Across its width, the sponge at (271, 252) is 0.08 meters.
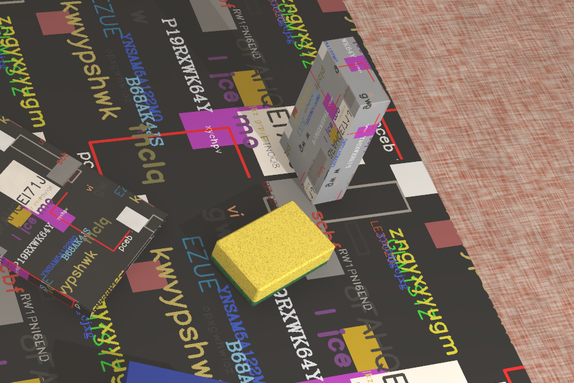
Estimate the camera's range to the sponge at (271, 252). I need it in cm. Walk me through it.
Physical size = 8.0 cm (from the question)
Edges: (254, 220), (291, 284)
Size in pixels = sqrt((291 - 254)^2 + (284 - 220)^2) = 74 px
Focal length ≈ 1560 px
Distance from the camera = focal length * physical size / size in pixels = 1560 * 8.0 / 74 = 168.6 cm
